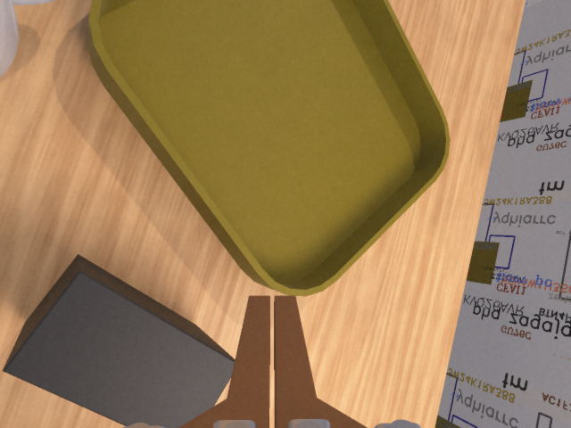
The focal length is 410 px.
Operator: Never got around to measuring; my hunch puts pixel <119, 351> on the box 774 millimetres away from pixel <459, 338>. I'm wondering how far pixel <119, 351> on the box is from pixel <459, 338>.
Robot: About 572 millimetres
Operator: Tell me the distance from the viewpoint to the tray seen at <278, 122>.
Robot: About 311 millimetres
